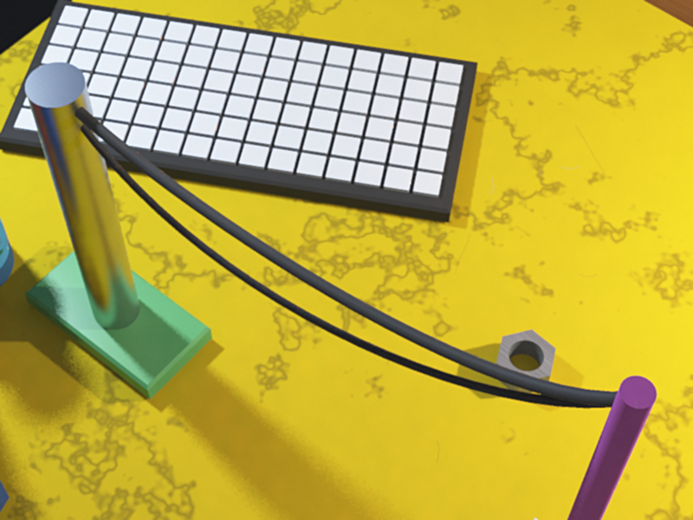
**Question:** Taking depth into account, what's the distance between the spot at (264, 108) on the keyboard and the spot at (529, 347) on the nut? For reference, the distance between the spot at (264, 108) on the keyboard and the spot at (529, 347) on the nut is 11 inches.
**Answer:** 11 inches

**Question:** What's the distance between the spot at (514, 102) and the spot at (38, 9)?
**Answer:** approximately 66.3 inches

